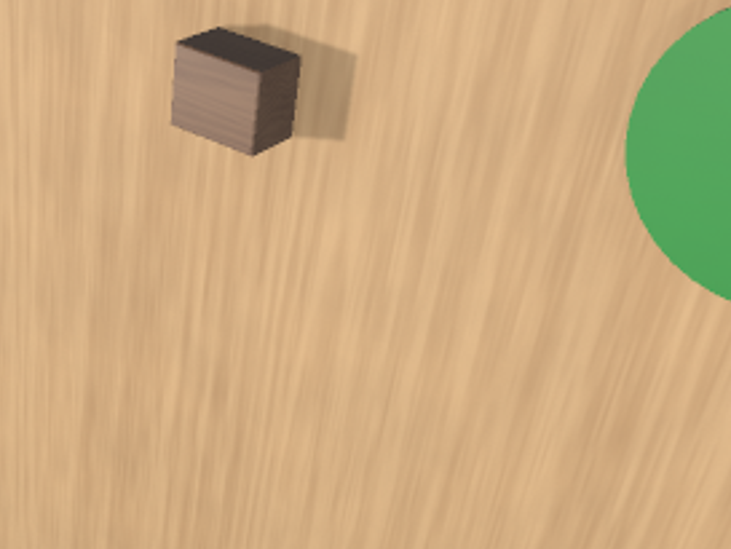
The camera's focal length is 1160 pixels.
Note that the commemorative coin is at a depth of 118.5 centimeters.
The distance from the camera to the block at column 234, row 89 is 44.2 centimeters.
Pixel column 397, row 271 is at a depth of 47.1 centimeters.
